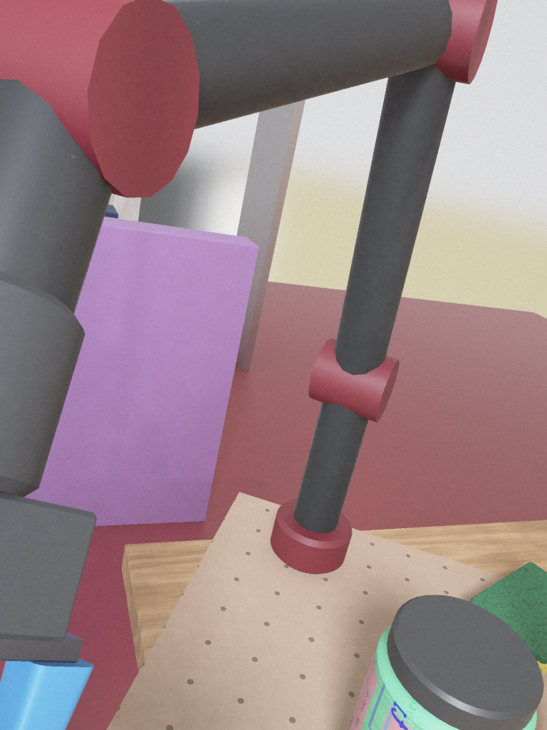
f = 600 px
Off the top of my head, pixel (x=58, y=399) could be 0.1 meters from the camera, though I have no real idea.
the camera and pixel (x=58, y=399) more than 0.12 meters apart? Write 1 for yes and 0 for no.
1
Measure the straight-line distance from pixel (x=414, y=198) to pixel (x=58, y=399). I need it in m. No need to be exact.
0.3 meters.
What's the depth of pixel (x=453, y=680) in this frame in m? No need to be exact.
0.27 meters.
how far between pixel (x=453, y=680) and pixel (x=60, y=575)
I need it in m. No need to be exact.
0.2 meters.
